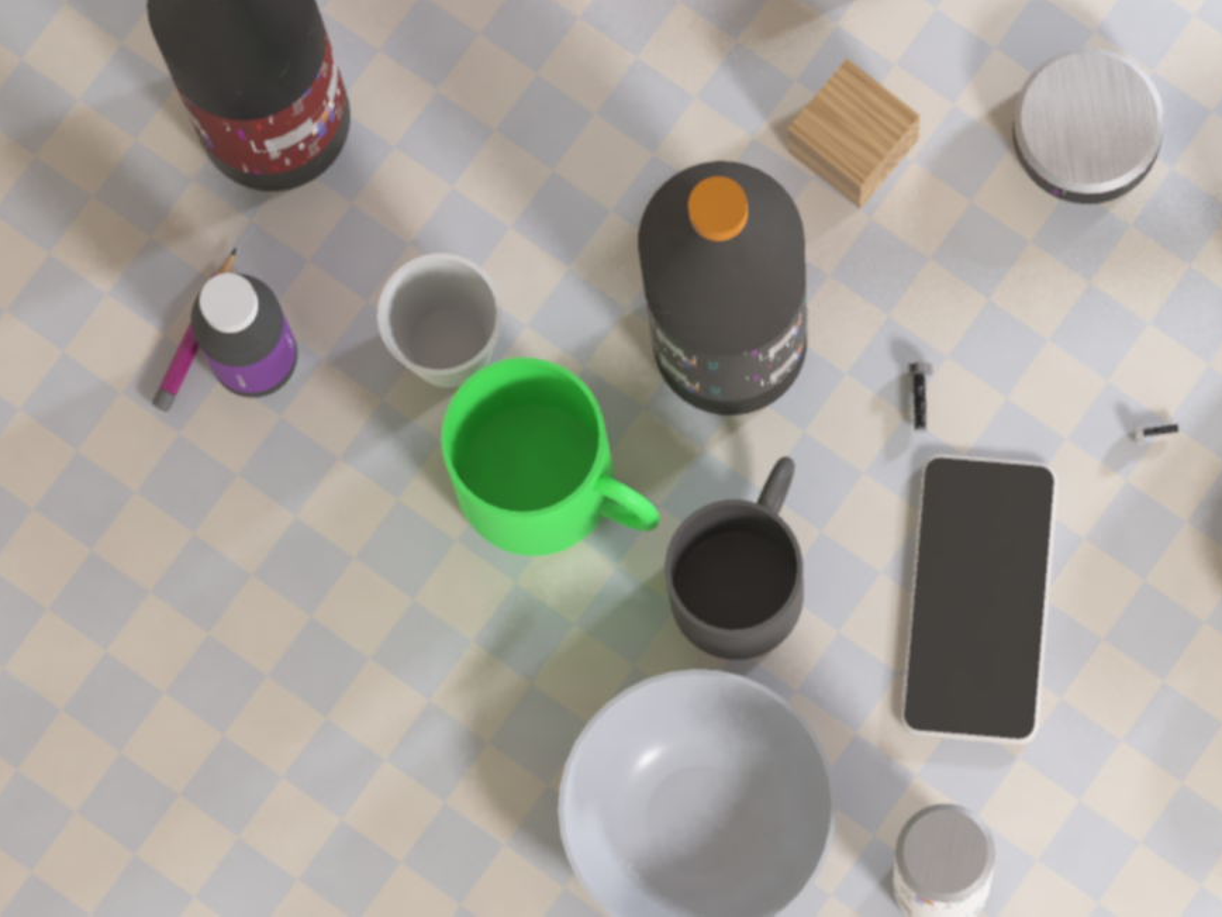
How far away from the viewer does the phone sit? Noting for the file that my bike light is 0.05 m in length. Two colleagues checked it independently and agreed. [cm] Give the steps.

True size: about 15.9 cm
Opposite edges: (967, 740), (991, 459)
Apparent size = sqrt((991 - 967)^2 + (740 - 459)^2) = 282 px
Focal length: about 5470 px
Depth = focal length * true size / apparent size = 5470 * 15.9 / 282 = 308.4 cm
